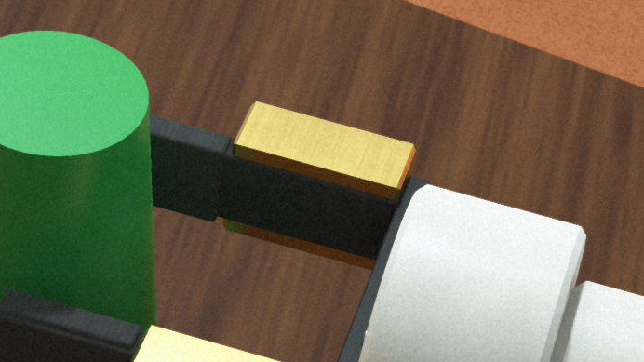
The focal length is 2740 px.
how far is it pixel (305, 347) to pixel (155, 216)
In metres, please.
0.068
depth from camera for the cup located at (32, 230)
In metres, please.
0.646
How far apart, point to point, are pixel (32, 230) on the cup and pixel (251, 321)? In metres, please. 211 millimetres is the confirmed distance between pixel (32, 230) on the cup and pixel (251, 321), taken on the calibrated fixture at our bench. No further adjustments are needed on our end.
0.211
